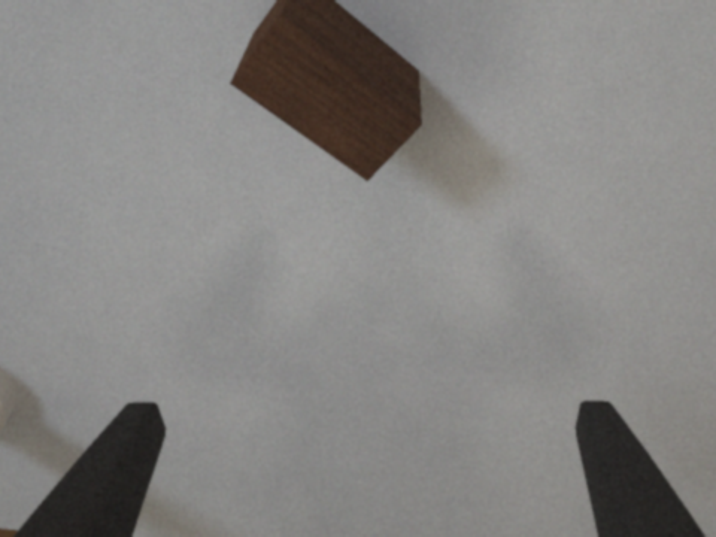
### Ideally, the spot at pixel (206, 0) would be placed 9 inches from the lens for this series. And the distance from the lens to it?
12 inches

